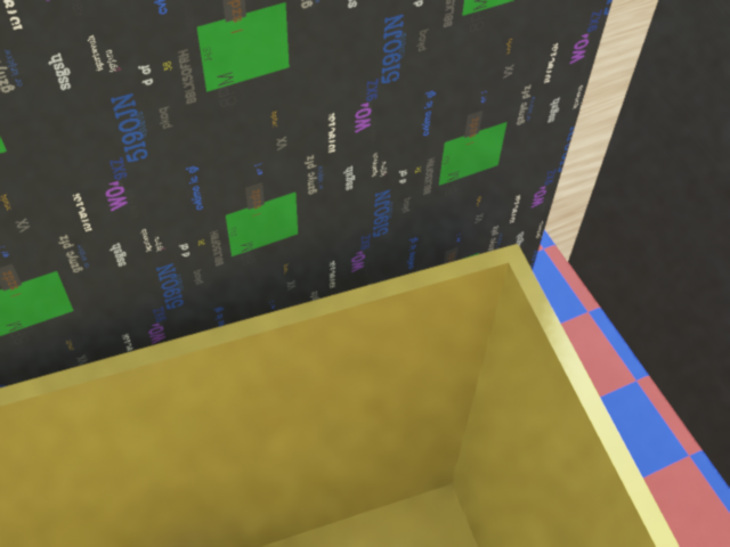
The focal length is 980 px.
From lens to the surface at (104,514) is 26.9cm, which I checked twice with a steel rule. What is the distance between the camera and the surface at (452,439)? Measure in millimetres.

Roughly 311 mm.

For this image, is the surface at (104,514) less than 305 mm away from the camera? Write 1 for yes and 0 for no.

1

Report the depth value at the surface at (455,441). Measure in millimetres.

Roughly 314 mm.

